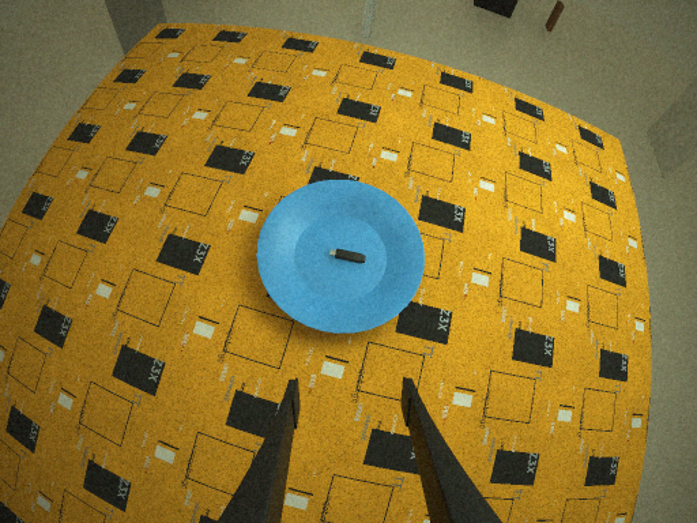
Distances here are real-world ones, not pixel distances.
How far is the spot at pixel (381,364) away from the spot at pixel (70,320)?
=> About 0.398 metres
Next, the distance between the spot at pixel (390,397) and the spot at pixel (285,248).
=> About 0.208 metres
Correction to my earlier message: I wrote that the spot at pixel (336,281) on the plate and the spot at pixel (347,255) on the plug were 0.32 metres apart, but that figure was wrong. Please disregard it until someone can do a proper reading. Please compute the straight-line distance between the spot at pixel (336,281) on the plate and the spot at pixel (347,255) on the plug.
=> About 0.033 metres
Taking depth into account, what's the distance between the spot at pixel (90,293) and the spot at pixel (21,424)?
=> About 0.215 metres
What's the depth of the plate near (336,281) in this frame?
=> About 0.413 metres
